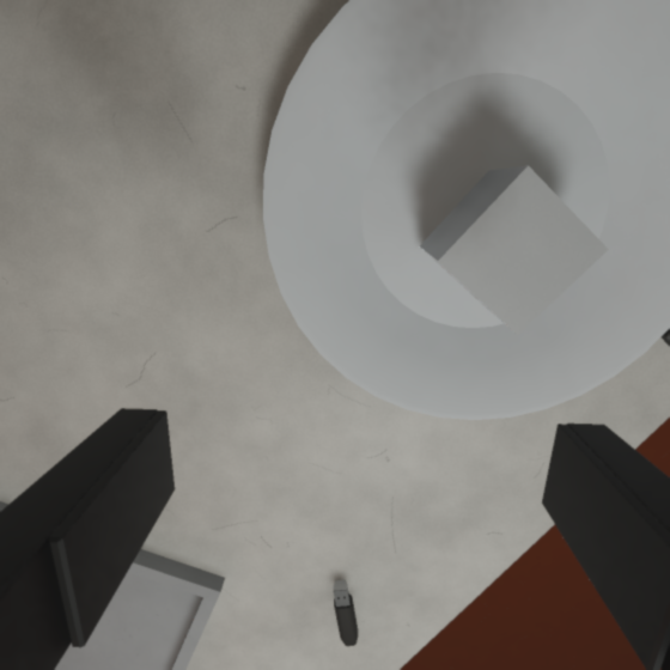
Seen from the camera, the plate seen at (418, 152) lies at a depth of 18.1 cm.
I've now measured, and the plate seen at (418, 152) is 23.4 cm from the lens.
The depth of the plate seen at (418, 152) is 23.4 cm.
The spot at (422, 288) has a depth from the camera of 25.7 cm.
